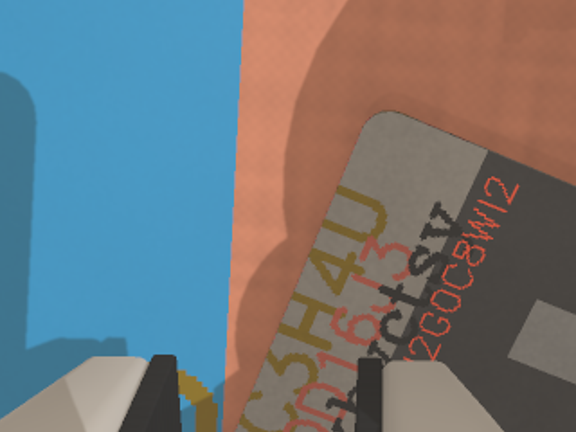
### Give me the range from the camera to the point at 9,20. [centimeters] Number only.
10.8

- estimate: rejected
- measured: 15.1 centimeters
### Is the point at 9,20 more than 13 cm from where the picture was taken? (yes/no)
yes

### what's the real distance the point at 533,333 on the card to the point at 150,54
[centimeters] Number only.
7.4

